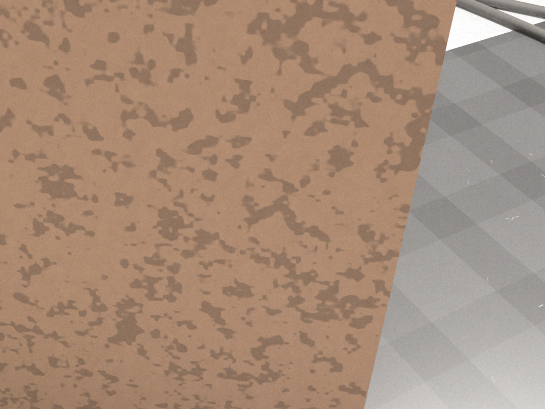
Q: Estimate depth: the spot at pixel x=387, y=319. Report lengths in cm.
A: 34.2 cm
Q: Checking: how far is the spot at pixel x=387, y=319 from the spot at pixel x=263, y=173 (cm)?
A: 20.3 cm
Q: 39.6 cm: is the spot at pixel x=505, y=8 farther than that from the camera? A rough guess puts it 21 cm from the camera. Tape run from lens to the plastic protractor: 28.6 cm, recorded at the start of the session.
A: yes
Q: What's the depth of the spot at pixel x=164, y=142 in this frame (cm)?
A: 14.8 cm
